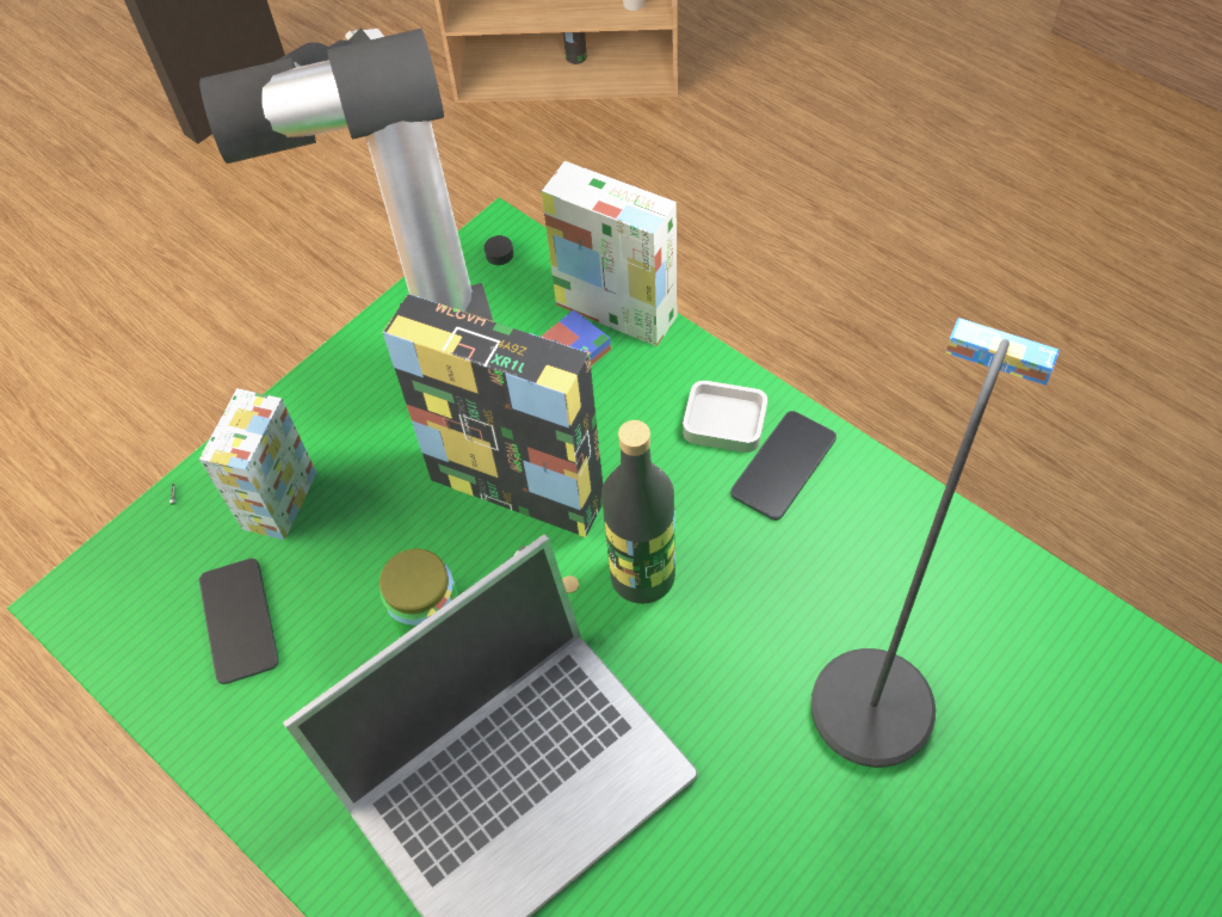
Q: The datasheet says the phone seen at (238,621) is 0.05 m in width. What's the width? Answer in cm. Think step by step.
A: Physical span = 5.0 cm (your figure)
So the width is 5.0 cm.
